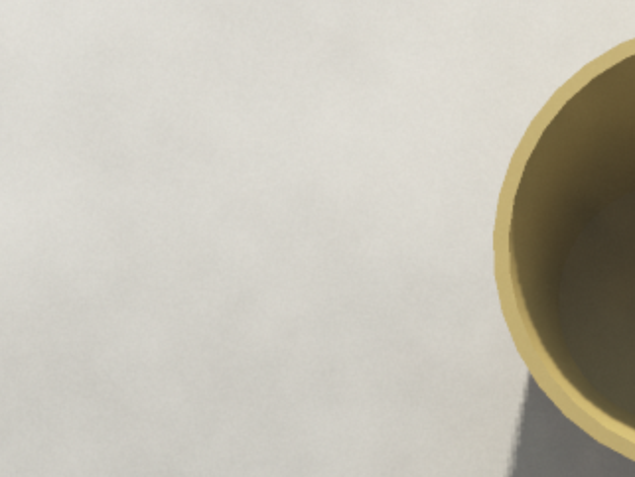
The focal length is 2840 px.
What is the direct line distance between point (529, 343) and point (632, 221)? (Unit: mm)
120 mm.
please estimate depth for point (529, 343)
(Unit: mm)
536 mm.
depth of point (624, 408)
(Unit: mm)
644 mm.
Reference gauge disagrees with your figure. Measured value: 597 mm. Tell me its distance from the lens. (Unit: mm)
597 mm.
